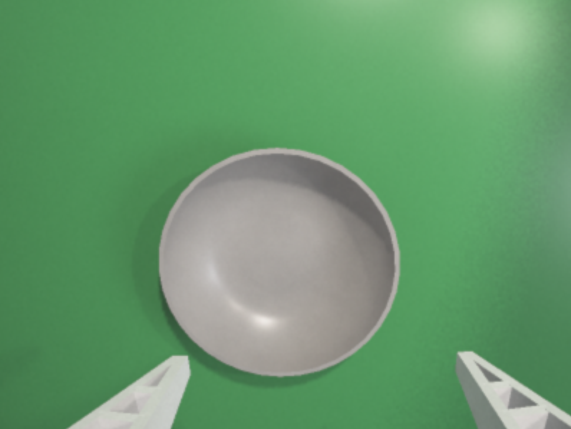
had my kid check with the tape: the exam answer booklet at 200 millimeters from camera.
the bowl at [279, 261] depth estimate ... 320 millimeters
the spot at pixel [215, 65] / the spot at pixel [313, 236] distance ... 129 millimeters
